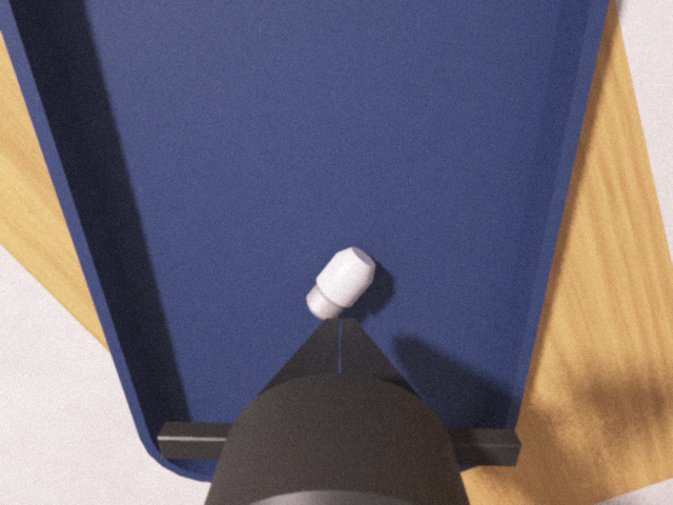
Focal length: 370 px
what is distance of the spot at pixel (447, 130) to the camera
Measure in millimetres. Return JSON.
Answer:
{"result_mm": 167}
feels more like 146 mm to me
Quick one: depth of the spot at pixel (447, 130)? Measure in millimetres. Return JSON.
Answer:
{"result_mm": 167}
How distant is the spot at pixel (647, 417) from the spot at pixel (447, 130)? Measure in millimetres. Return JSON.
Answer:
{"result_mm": 235}
